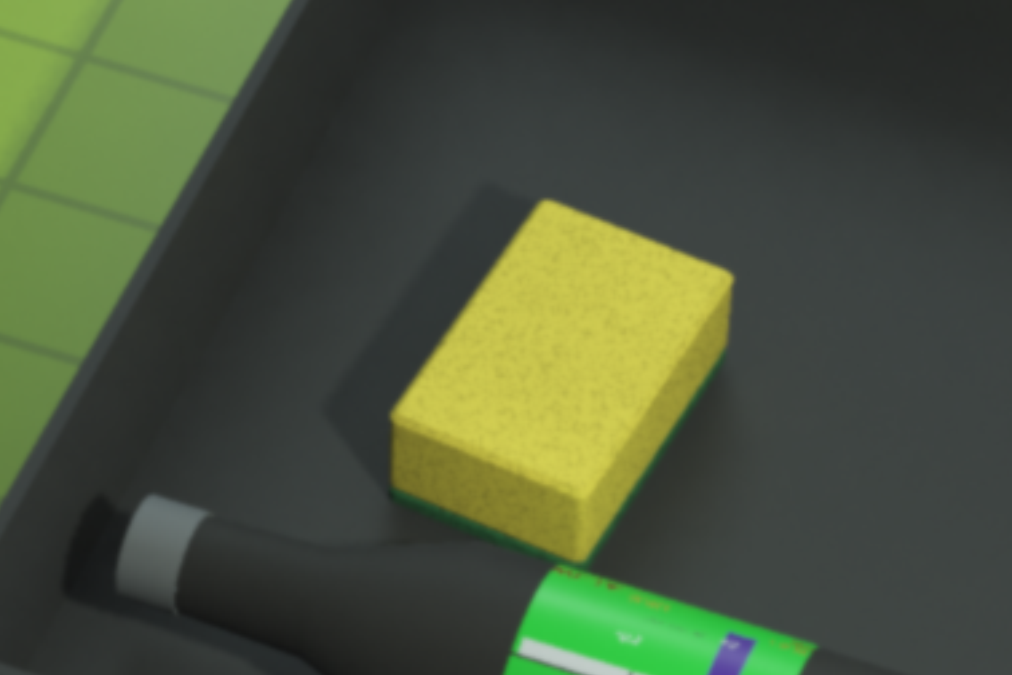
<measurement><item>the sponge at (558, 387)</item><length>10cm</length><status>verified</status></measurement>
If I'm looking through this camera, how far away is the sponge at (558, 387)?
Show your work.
Actual size = 10.0 cm, as given
Opposite edges: (463, 531), (652, 242)
Apparent size = √((652 - 463)² + (531 - 242)²) = 345 px
Focal length ≈ 5950 px
Depth = focal length × actual size / apparent size = 5950 × 10.0 / 345 = 172.5 cm
